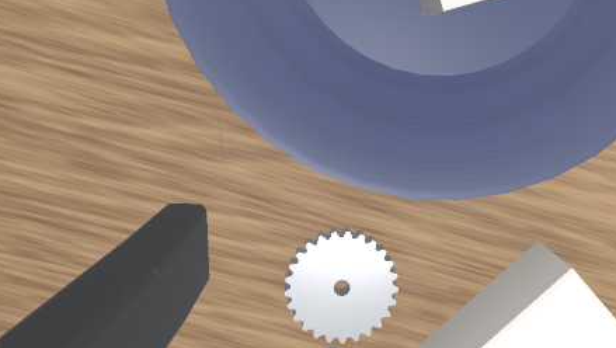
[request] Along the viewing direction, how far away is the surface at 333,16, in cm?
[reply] 27.4cm
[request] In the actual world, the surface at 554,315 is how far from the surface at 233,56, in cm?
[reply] 13.1cm
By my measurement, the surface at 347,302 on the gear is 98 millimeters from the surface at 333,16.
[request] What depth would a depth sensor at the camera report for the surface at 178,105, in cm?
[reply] 28.2cm
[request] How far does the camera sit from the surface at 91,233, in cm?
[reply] 28.8cm
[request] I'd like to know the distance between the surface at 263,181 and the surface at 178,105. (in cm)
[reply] 3.9cm
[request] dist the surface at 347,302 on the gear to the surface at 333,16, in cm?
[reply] 9.8cm
